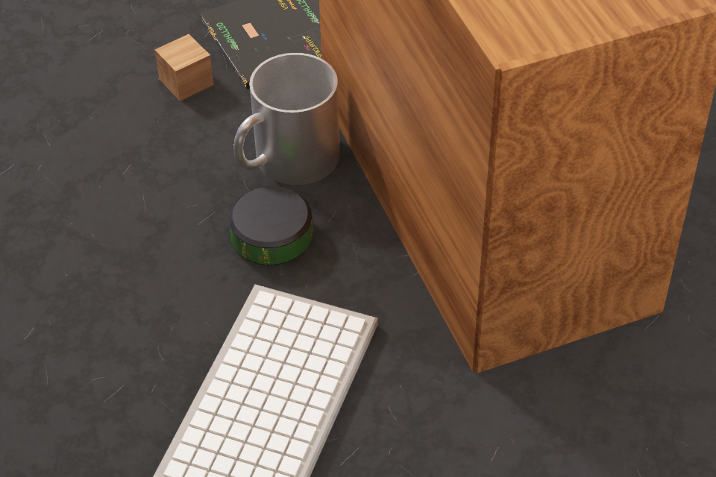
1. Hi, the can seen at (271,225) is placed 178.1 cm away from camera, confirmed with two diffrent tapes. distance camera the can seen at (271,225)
178.1 cm.
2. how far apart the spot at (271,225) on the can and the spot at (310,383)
Approx. 23.1 cm.
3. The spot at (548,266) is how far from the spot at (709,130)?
Approx. 48.3 cm.
